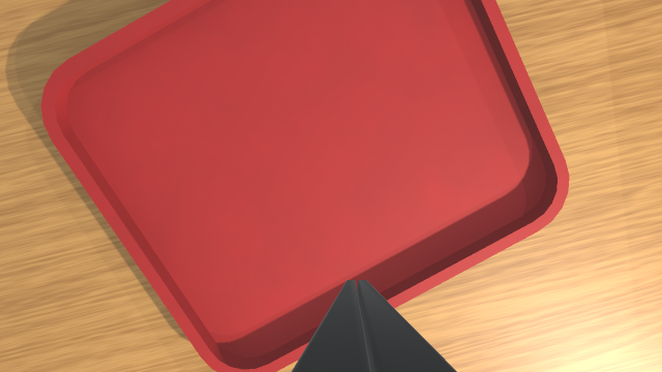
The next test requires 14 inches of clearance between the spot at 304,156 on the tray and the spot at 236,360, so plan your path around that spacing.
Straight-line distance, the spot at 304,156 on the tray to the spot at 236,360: 6 inches.
